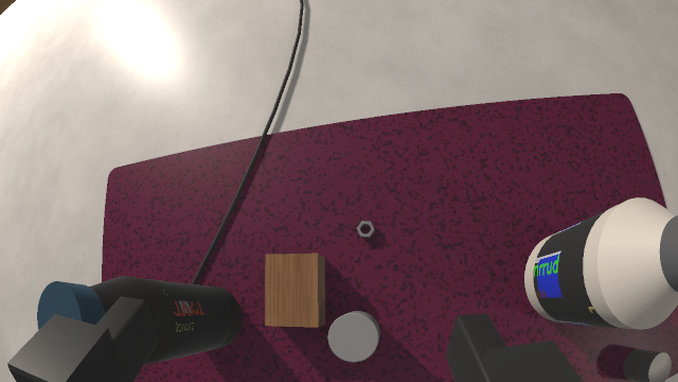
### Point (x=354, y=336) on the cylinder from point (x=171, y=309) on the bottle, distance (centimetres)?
9.5 centimeters

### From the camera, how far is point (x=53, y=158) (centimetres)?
28.7 centimeters

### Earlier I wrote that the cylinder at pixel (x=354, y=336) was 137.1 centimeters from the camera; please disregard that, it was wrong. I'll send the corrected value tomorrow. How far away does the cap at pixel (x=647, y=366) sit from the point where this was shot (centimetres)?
13.9 centimeters

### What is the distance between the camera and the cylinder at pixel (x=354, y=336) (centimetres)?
17.7 centimeters

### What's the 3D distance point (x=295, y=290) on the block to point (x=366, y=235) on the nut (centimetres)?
5.5 centimeters

